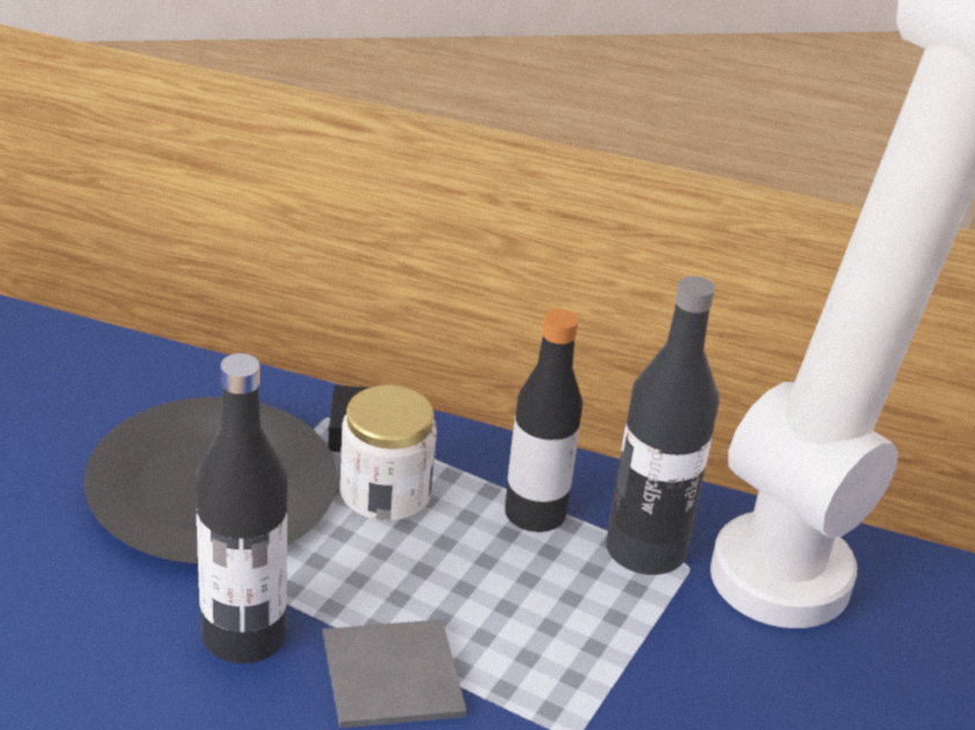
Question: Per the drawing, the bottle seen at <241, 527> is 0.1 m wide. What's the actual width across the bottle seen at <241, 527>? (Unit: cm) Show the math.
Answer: True size ≈ 10.0 cm, as given
Answer: 10.0 cm
